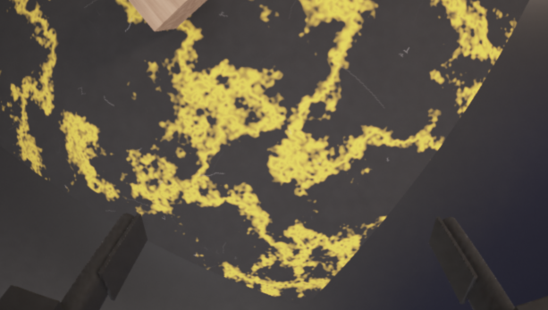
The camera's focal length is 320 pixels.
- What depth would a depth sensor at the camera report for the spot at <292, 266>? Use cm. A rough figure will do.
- Estimated at 29 cm.
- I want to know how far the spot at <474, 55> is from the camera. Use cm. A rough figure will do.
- Approximately 21 cm.
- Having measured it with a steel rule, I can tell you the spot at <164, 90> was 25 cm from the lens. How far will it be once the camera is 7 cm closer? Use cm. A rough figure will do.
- That would be 18 cm.
